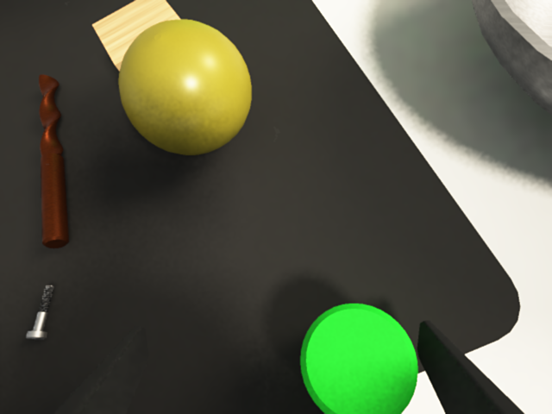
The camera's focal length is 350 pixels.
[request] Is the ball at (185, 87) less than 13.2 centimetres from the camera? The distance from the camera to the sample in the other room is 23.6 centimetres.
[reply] Yes
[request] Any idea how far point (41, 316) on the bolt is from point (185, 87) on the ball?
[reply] ~9 centimetres
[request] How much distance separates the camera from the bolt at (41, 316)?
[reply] ~11.9 centimetres
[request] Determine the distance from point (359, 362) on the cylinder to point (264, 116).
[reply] ~10 centimetres
